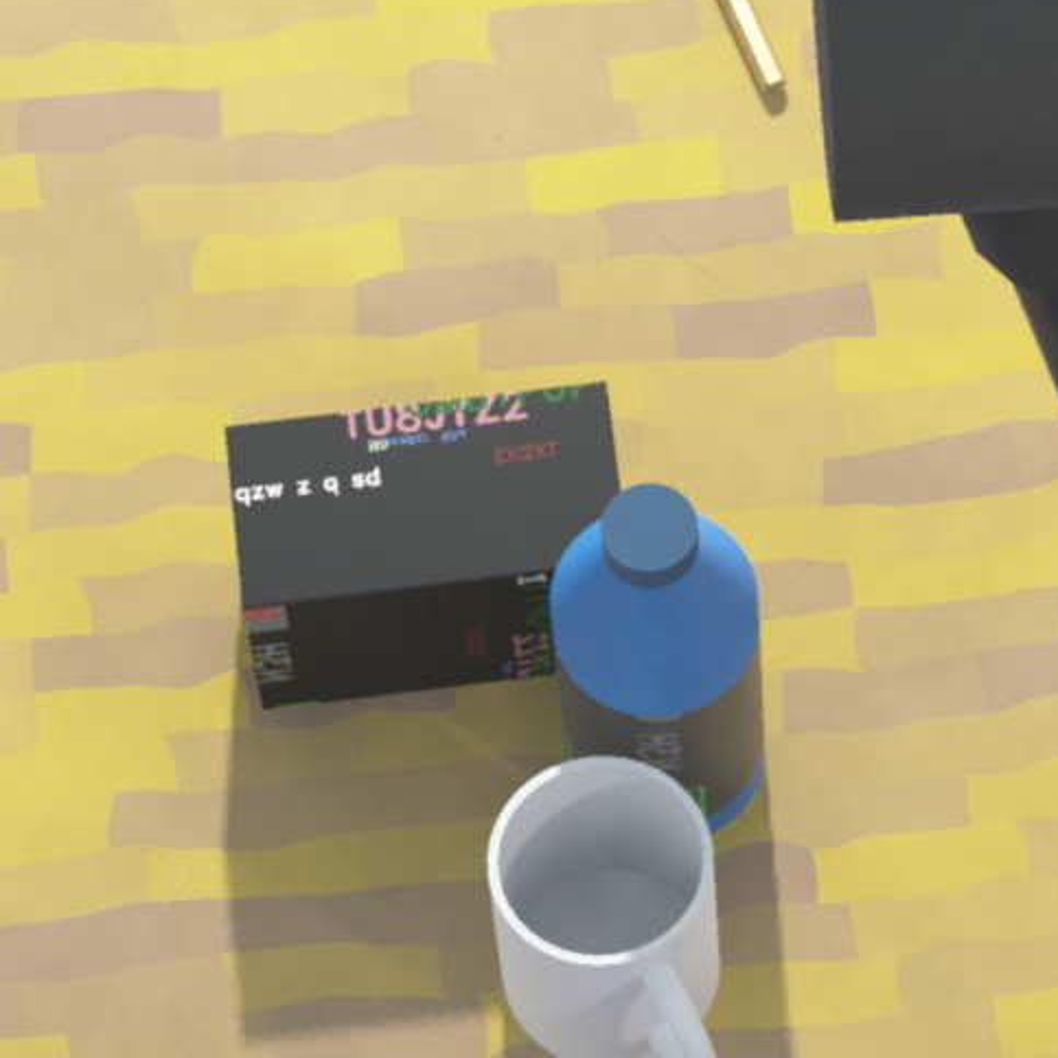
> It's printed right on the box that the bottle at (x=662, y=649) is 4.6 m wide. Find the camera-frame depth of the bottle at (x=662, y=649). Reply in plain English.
2.16 m, roughly.
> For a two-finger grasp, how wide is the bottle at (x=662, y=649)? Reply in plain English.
I think there's been a mix-up: it looks like 0.06 m, not 4.6 m.
